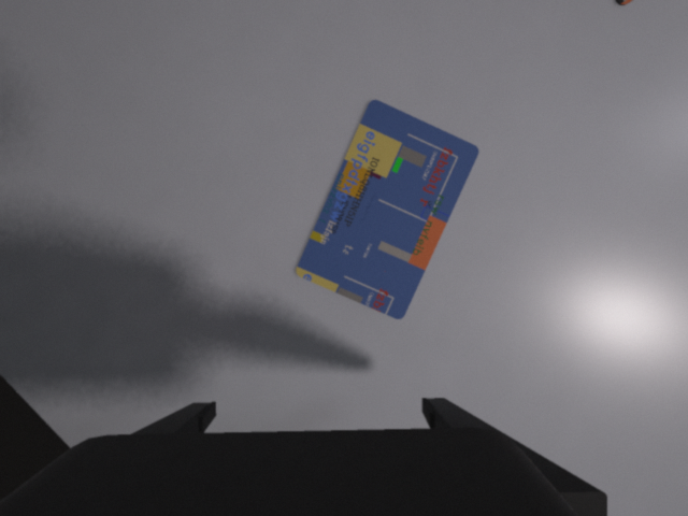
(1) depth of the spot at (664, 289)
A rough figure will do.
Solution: roughly 19 cm
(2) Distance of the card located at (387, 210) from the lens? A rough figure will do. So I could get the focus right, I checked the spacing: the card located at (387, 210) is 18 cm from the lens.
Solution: 18 cm
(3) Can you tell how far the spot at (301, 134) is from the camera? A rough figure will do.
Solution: roughly 18 cm
